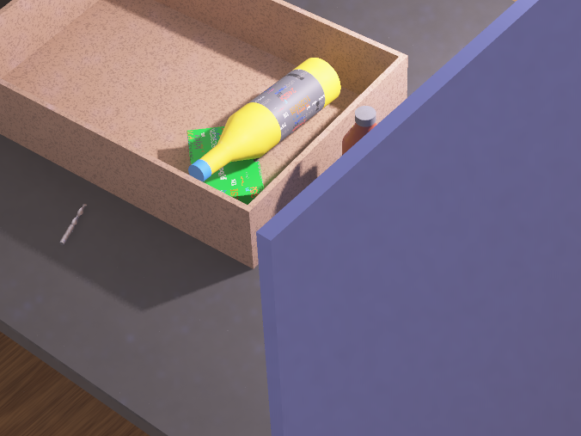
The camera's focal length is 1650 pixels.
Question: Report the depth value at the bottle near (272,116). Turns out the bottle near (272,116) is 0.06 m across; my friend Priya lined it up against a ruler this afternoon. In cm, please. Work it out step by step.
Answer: Actual size = 6.0 cm (given)
Endpoints: (247, 103), (277, 143)
Size in pixels = √((277 − 247)² + (143 − 103)²) = 50 px
Distance = focal length × actual size / size in pixels = 1650 × 6.0 / 50 = 198.0 cm
